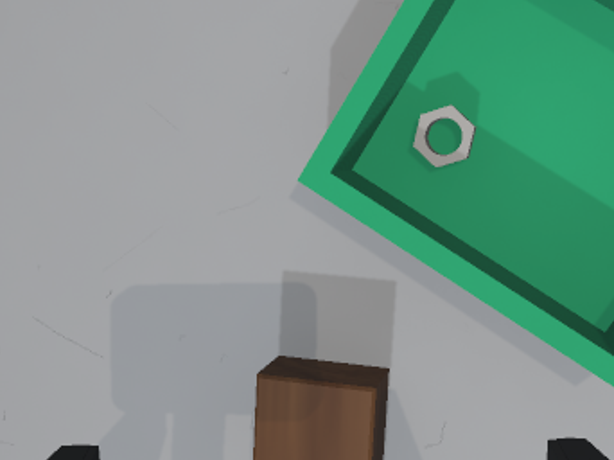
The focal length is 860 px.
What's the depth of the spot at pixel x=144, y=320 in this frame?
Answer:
294 millimetres.
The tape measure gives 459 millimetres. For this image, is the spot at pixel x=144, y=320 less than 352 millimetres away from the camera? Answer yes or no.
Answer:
No.
